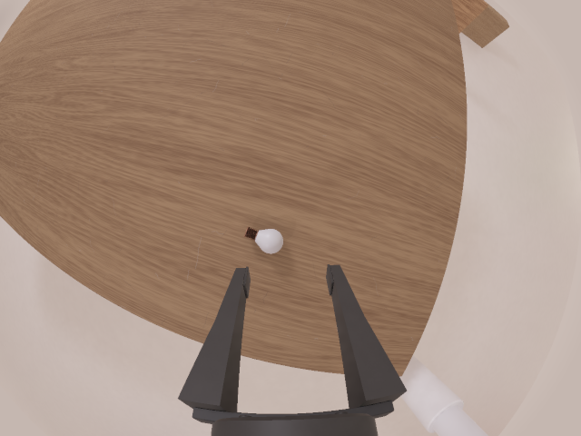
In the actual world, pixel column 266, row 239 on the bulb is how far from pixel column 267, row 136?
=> 4.5 inches
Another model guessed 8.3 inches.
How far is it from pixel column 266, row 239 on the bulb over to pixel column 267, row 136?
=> 4.5 inches
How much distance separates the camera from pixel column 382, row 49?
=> 10.2 inches
